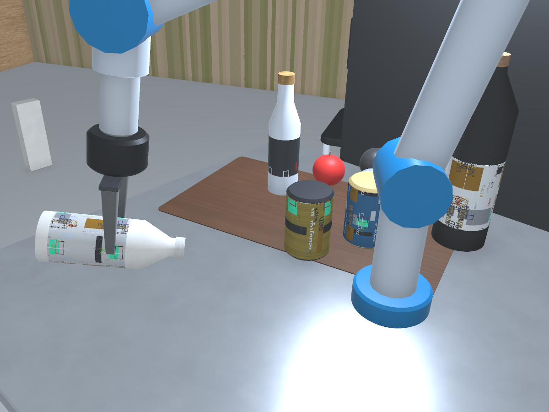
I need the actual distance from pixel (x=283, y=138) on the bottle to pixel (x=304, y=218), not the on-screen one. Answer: 230 mm
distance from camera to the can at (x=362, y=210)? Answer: 816 mm
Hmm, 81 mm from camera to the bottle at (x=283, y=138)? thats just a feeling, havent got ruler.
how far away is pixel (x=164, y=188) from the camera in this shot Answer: 1027 mm
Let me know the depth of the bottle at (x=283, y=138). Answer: 954 mm
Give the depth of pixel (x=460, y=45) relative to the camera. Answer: 533 mm
